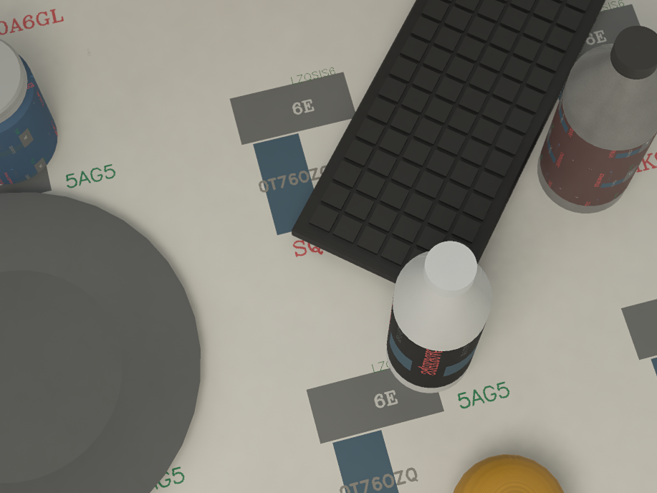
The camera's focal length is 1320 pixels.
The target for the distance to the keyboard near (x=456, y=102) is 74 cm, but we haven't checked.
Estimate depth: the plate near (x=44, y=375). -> 92.2 cm
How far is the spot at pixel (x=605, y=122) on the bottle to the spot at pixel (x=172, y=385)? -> 34.1 cm
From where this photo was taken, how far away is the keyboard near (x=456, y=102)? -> 98.2 cm
